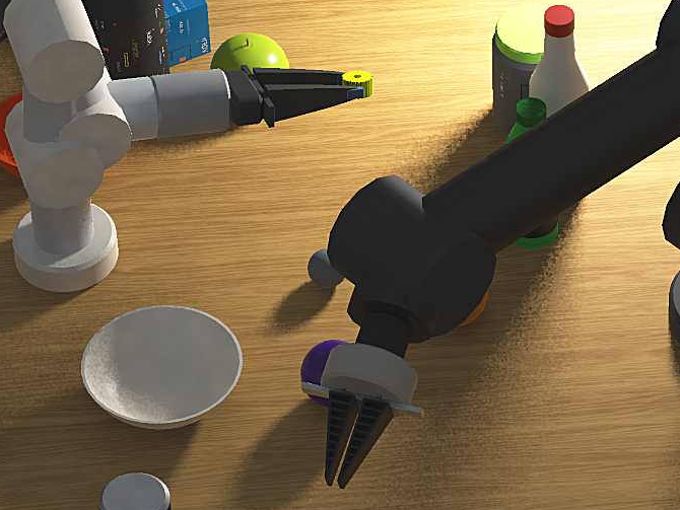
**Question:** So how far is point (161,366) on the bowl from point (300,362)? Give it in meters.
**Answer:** 0.14

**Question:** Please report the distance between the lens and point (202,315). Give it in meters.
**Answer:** 4.12

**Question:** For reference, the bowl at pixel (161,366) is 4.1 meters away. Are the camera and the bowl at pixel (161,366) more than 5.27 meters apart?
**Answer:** no

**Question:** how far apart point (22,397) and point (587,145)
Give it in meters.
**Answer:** 0.64

